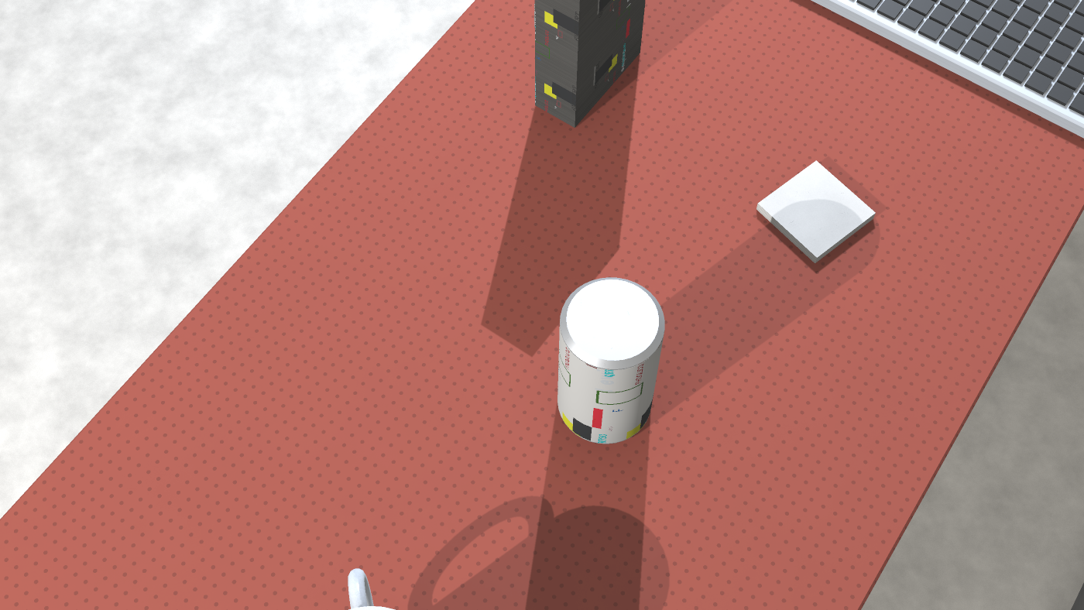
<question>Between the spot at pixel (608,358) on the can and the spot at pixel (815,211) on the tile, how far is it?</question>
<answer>The distance is about 0.273 meters.</answer>
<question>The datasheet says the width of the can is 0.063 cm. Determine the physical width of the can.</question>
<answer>I think there's been a mix-up: it looks like 0.063 meters, not 0.063 cm.</answer>
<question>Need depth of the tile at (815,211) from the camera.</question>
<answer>Its depth is about 1.007 meters.</answer>
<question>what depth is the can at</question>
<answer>0.816 meters.</answer>
